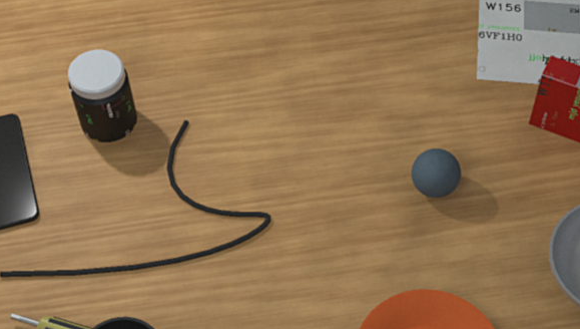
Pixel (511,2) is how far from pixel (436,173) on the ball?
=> roughly 313 mm
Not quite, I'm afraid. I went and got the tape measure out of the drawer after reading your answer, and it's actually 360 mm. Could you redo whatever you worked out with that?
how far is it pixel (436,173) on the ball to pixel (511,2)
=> 360 mm
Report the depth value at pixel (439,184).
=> That's 1328 mm.
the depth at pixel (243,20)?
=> The depth is 1547 mm.
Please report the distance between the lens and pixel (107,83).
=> That's 1348 mm.
